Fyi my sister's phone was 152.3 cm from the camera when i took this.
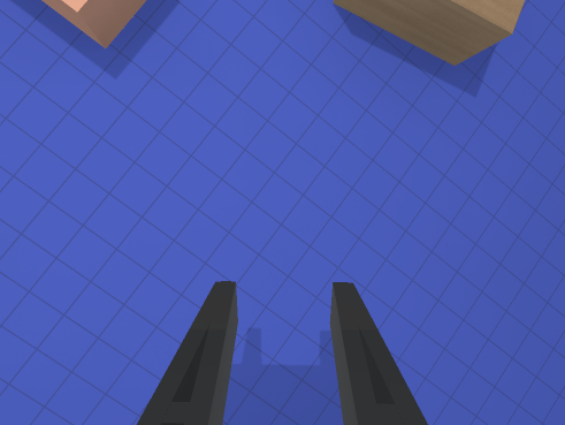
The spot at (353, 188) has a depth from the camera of 14.2 cm.
